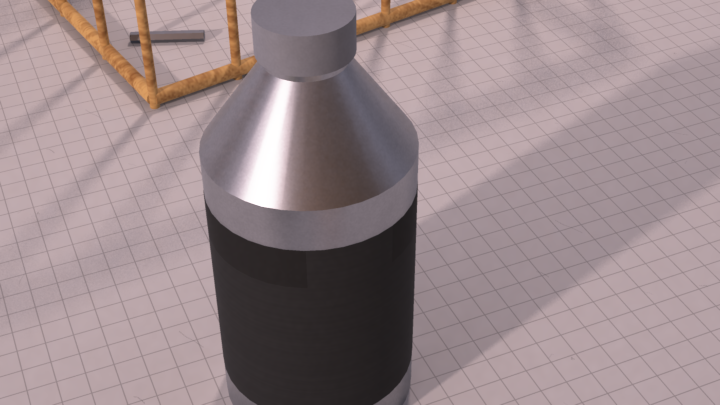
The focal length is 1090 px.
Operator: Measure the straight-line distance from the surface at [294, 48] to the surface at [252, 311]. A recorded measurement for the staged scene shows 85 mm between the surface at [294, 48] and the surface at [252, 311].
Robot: I get 85 mm.
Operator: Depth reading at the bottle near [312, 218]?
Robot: It's 298 mm away.
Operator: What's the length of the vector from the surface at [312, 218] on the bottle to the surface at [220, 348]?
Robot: 113 mm
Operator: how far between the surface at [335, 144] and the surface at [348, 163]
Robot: It comes to 6 mm.
